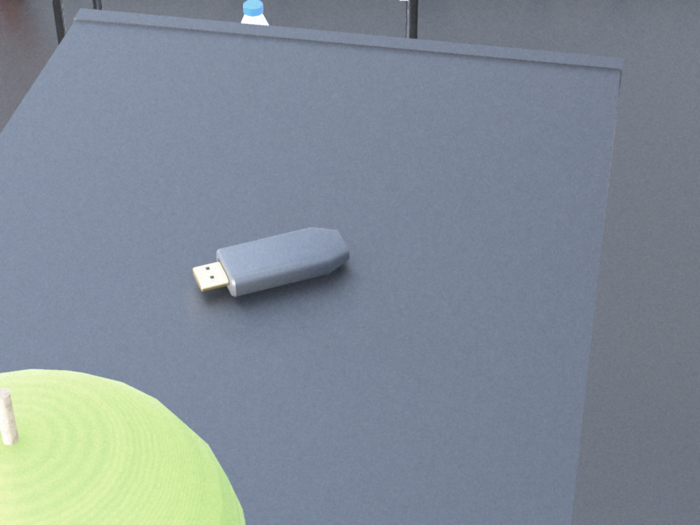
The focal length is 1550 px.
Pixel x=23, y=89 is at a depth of 2963 mm.
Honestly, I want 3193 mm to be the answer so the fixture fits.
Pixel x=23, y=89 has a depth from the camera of 2963 mm.
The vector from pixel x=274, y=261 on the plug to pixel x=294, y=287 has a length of 8 mm.
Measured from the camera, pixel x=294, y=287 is 381 mm away.
